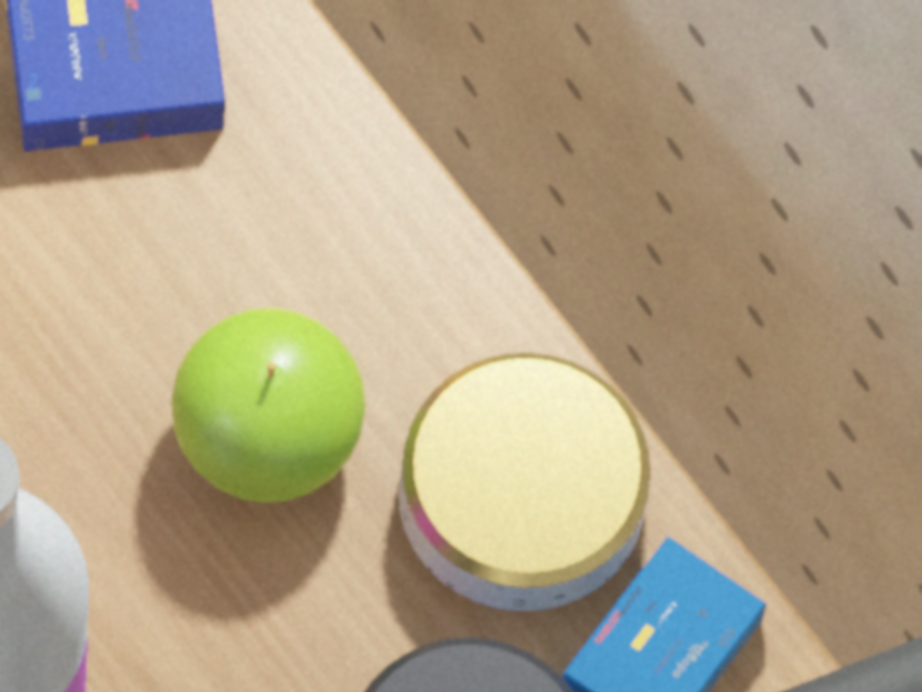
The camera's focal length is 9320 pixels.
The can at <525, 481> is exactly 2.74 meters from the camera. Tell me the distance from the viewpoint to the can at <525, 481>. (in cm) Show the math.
Distance ≈ 274.0 cm (as stated)
So the depth is 274.0 cm.
